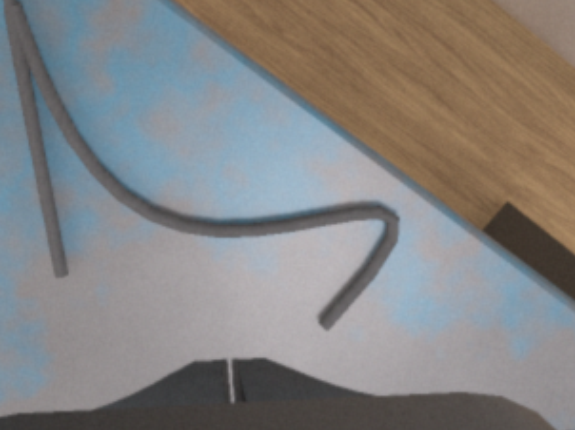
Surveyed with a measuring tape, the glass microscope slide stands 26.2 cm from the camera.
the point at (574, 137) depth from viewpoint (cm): 124
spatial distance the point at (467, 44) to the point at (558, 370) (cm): 91.7
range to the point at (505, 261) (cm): 31.5
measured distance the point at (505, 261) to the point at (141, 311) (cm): 15.5
